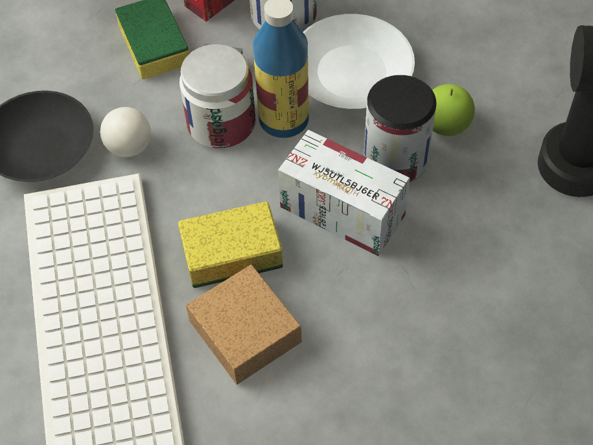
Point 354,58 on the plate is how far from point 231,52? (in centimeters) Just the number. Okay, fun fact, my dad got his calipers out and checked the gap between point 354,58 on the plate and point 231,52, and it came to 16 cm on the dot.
16

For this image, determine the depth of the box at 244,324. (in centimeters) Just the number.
91.6

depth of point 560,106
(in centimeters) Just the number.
108

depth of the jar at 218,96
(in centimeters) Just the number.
98.9

